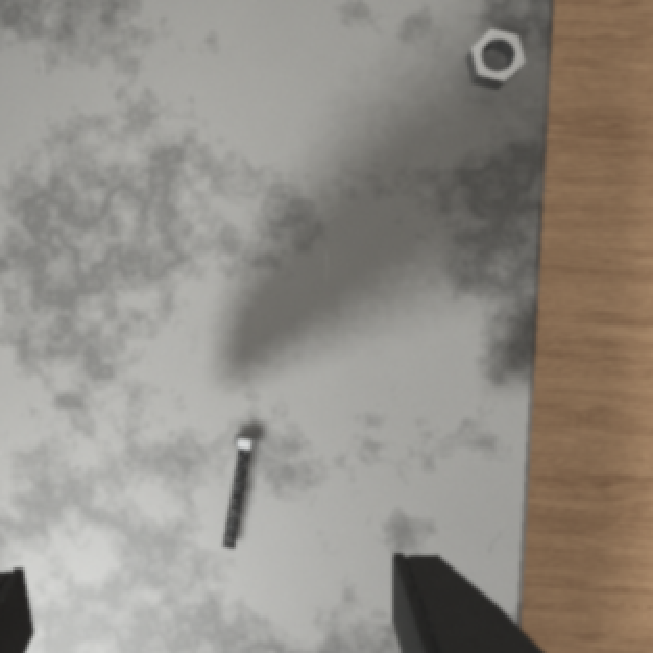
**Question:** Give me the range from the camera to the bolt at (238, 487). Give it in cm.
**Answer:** 17.5

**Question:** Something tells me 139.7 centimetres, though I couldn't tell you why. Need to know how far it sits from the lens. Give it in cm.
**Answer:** 17.5

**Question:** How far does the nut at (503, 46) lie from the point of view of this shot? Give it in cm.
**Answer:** 17.7

